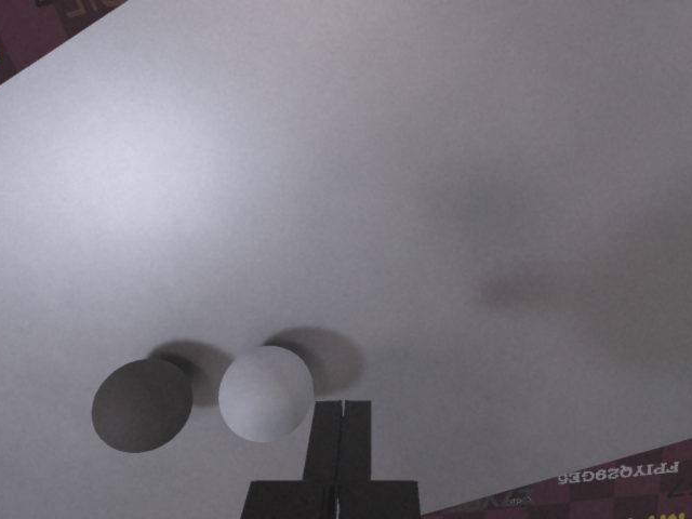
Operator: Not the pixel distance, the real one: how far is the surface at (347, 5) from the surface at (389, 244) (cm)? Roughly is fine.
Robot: 9cm
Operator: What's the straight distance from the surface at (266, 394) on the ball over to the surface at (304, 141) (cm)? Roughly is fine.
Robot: 10cm
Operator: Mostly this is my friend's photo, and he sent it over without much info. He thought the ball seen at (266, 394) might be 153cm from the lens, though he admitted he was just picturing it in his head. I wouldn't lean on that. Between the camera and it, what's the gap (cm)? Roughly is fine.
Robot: 17cm
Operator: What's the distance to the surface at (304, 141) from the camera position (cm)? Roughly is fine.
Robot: 16cm
